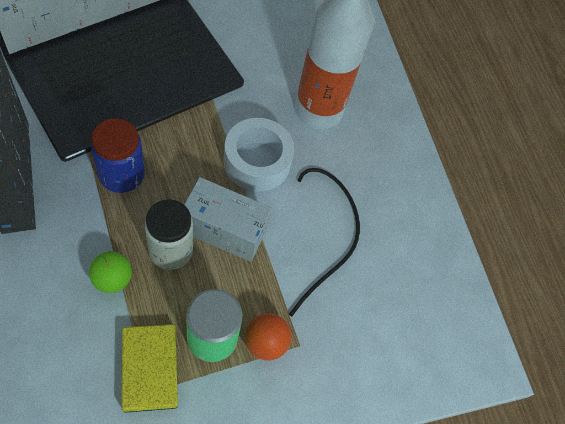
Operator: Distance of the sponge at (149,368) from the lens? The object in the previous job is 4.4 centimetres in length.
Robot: approx. 92 centimetres
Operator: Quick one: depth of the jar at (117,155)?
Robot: approx. 96.6 centimetres
